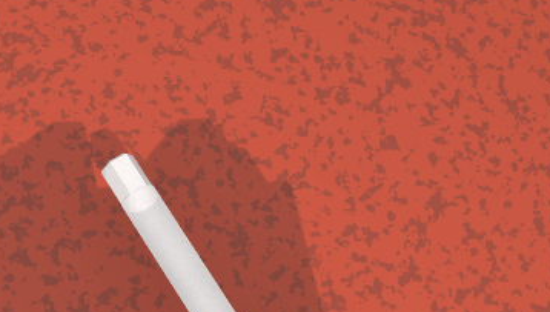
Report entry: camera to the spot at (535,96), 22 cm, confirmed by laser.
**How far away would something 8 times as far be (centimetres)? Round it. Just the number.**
176

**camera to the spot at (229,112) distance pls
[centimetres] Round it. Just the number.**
19

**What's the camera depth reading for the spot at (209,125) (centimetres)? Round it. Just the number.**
19

